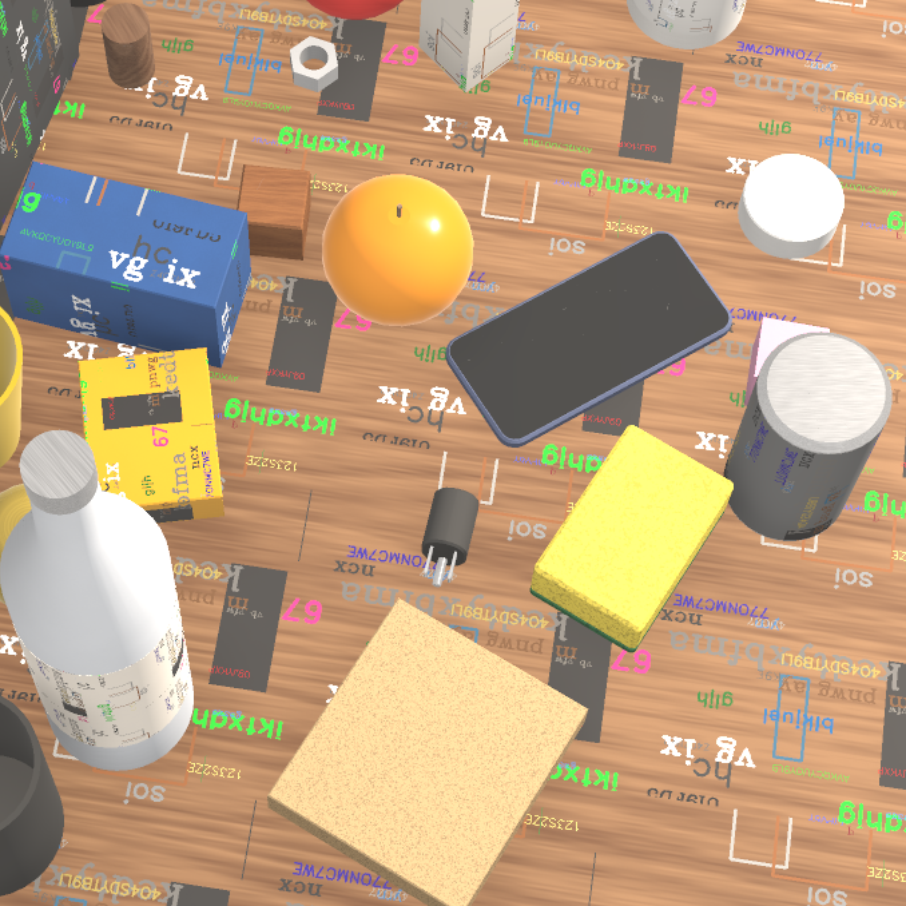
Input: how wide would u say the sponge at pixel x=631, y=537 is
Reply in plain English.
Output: Roughly 7 cm.
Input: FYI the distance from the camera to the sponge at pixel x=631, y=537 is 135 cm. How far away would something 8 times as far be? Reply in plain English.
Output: That comes to 1080 cm.
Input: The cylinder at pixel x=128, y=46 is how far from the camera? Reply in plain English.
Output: It's 146 cm away.
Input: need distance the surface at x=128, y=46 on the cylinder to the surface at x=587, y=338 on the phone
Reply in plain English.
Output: Straight line: 33 cm.
